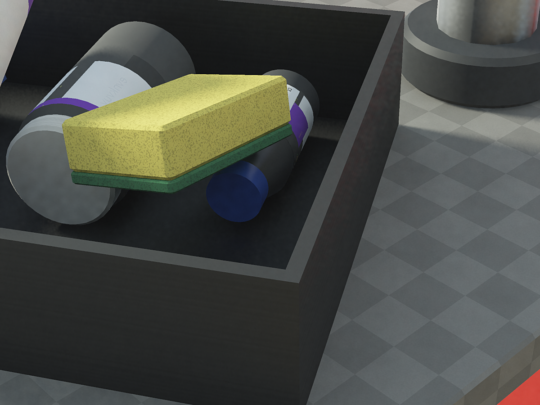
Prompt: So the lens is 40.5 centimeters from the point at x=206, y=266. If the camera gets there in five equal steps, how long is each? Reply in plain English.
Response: That would be 8.1 centimeters.

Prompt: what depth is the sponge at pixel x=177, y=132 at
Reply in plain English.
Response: 45.8 centimeters.

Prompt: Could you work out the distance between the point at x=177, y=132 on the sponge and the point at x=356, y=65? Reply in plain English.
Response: Straight line: 20 centimeters.

